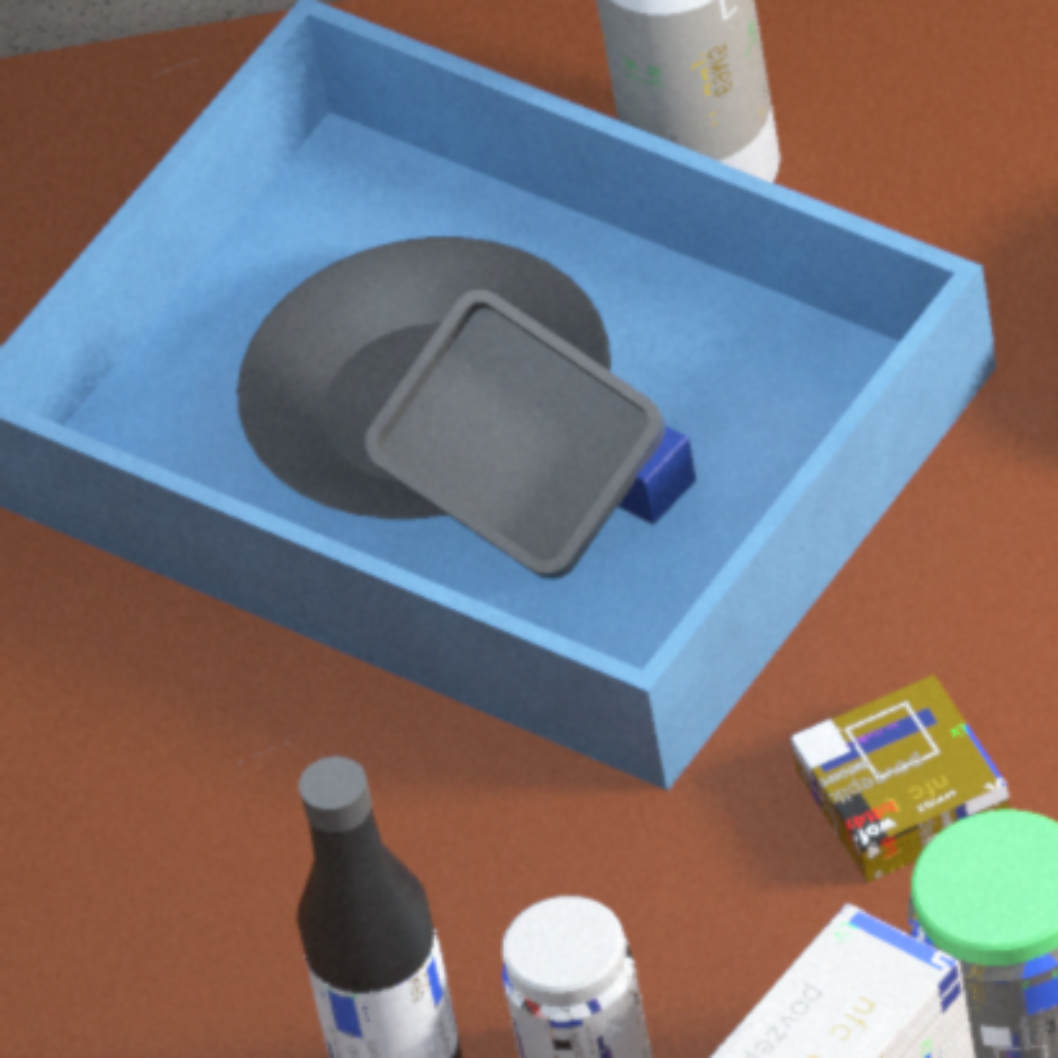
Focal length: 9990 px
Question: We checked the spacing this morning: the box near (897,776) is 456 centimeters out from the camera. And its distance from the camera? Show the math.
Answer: Depth = 456.0 cm (given)
Answer: 456.0 cm
